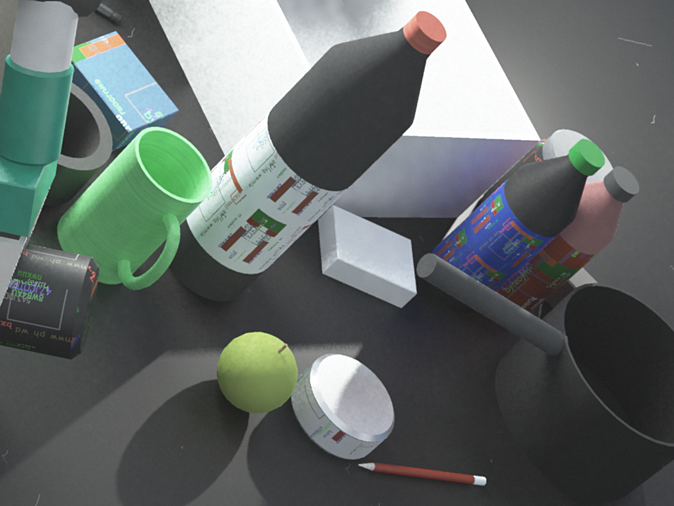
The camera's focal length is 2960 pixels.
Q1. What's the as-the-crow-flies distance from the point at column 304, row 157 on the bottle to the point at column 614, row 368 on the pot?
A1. around 0.49 m

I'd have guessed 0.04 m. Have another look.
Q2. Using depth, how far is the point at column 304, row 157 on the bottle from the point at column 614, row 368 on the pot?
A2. around 0.49 m

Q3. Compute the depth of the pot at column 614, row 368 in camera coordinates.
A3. around 2.67 m

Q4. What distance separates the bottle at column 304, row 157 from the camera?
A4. around 2.31 m

